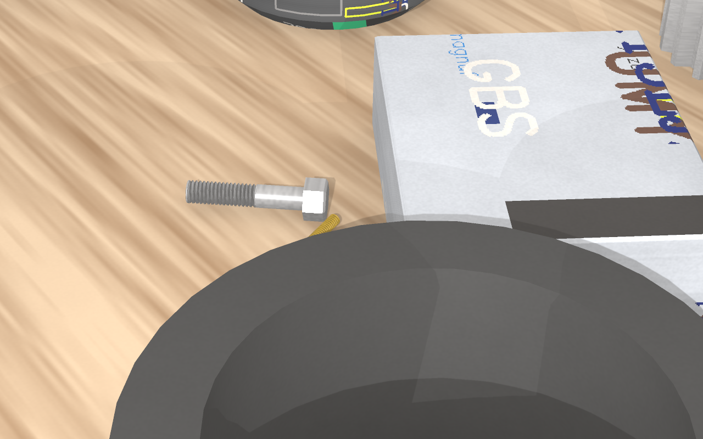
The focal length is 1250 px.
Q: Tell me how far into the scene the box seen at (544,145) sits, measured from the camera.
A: It's roughly 288 mm from the lens.
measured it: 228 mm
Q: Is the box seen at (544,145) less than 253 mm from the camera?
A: Yes
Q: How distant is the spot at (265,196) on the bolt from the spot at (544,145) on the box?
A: Straight line: 55 mm.
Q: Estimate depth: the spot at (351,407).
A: The depth is 190 mm.
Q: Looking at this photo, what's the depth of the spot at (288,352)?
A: 175 mm.
